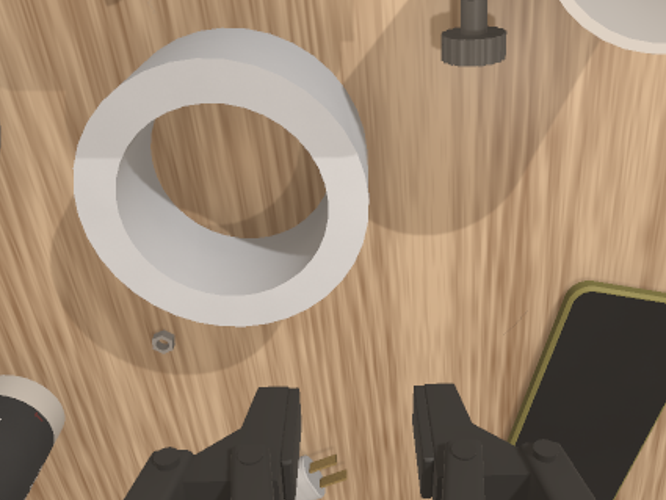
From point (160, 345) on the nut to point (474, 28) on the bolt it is 8.1 in.
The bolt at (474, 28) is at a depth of 9.8 in.
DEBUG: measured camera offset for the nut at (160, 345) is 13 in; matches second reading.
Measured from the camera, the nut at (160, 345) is 13 in away.
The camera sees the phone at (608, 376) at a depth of 12.8 in.
